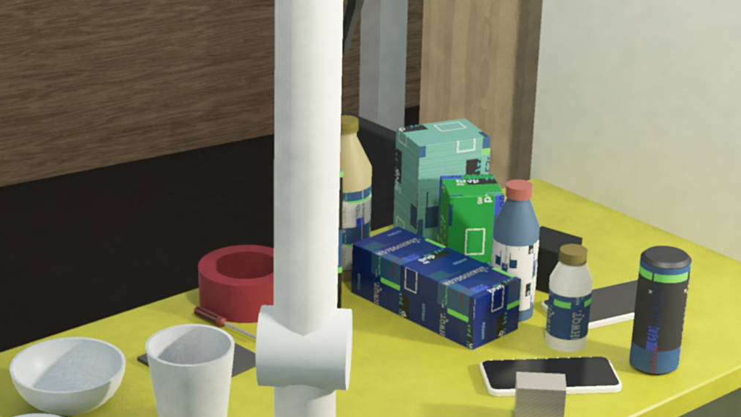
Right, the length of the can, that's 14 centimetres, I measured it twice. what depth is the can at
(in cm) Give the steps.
True size ≈ 14.0 cm (given)
Edge pixels: (653, 374), (667, 246)
Size in pixels = √((667 − 653)² + (374 − 246)²) = 129 px
Focal length ≈ 1540 px
Depth = focal length × true size / size in pixels = 1540 × 14.0 / 129 = 167.1 cm
